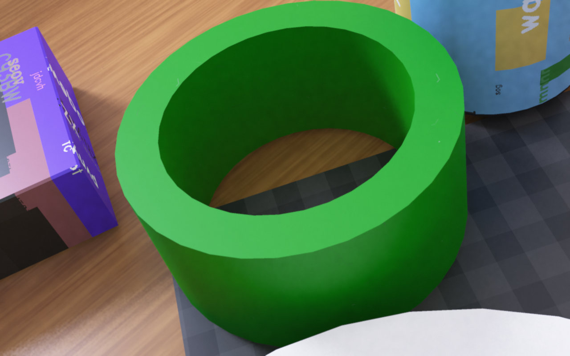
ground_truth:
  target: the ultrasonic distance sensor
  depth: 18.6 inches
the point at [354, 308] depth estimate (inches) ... 7.8
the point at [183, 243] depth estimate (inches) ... 7.3
